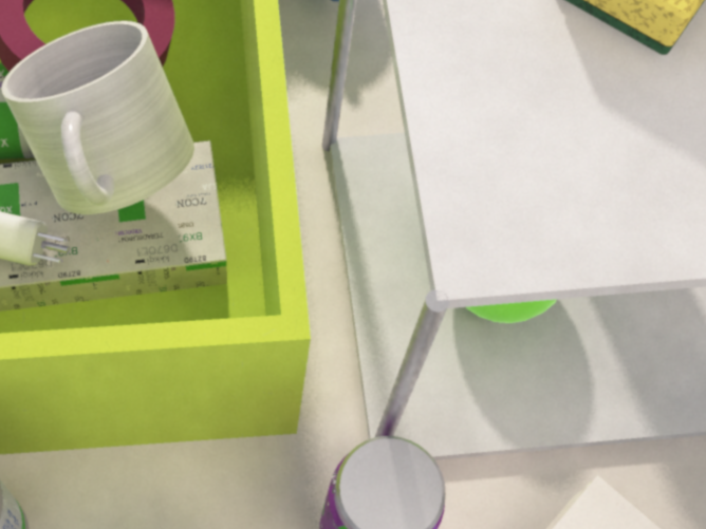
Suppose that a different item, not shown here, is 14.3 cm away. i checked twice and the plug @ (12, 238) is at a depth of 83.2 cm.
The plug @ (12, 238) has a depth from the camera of 83.2 cm.
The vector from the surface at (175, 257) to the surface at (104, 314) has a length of 7.8 cm.
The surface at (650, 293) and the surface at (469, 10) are 36.6 cm apart.
